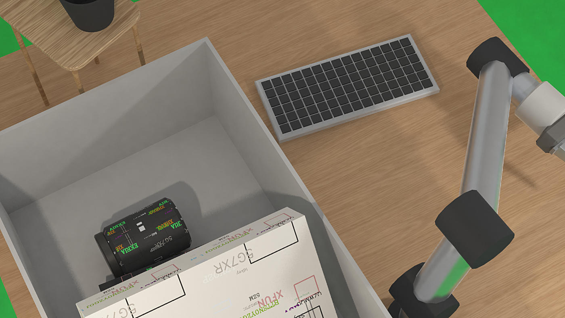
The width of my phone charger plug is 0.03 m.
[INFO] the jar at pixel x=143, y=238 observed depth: 1.43 m
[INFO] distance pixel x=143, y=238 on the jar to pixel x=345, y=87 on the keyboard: 0.46 m
